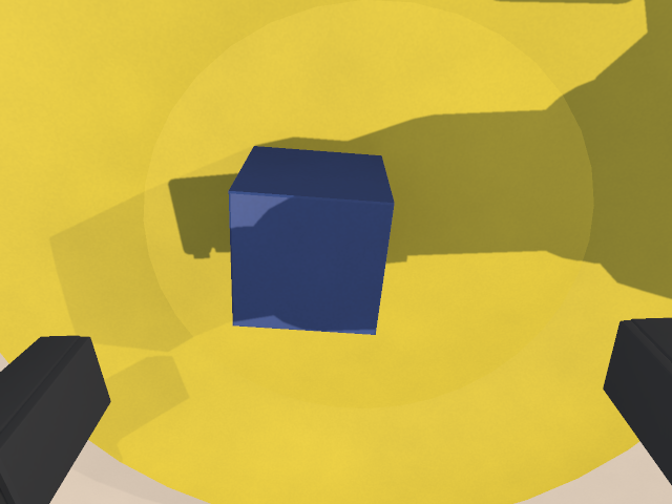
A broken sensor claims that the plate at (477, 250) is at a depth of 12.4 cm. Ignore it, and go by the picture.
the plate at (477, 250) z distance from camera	14.5 cm.
